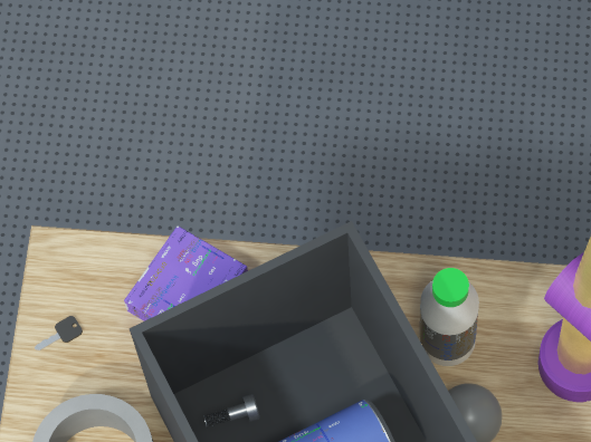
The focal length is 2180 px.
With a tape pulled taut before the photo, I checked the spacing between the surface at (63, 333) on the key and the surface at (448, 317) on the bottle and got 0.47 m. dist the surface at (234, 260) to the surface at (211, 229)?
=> 1.4 m
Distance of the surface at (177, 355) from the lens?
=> 2.43 m
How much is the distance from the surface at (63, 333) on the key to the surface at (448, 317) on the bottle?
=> 0.47 m
